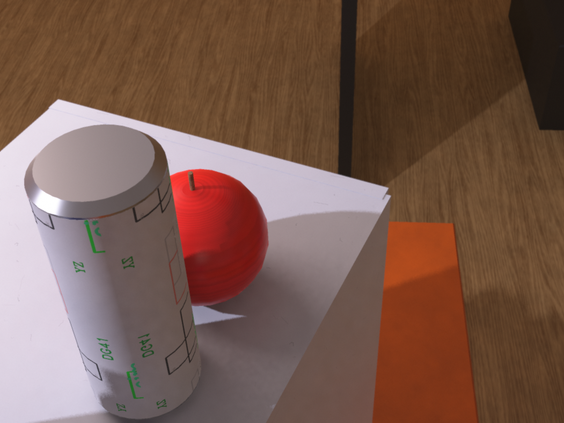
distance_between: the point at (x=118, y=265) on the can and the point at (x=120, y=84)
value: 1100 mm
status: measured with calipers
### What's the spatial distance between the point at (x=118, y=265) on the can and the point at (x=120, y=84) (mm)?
You said it's 1100 mm.

